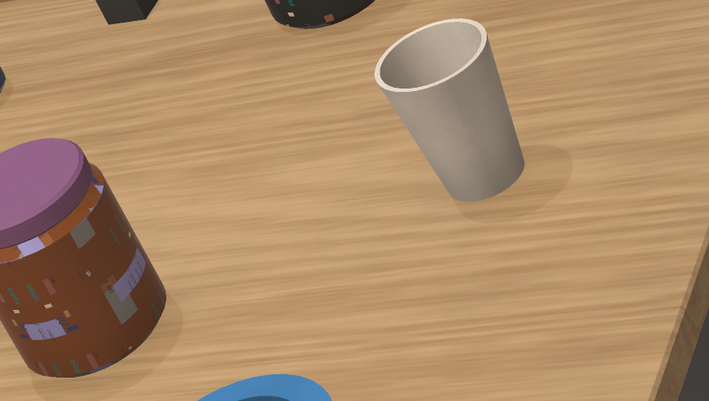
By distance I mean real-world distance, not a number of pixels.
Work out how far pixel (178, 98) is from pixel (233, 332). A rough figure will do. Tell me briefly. Somewhere around 27 cm.
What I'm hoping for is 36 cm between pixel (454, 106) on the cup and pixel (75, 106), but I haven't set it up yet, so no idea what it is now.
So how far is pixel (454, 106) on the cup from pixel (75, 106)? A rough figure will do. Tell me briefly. About 39 cm apart.
